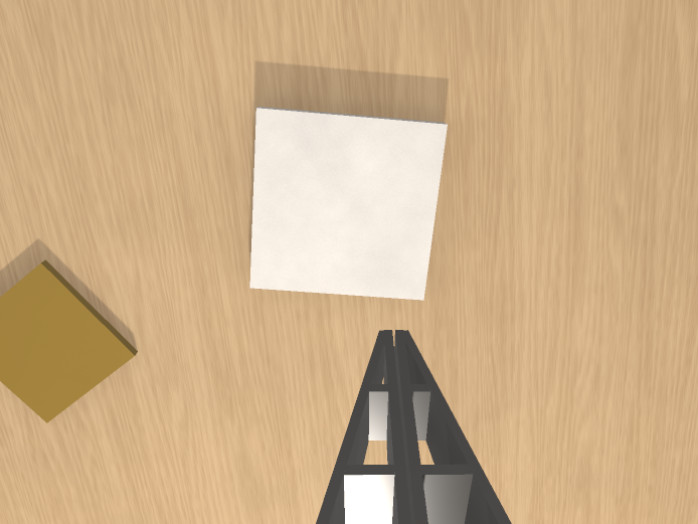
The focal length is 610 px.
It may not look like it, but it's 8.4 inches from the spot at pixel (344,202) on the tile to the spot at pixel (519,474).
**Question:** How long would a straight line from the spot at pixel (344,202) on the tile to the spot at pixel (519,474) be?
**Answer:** 8.4 inches

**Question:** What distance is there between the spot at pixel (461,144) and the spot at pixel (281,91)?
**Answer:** about 3.8 inches

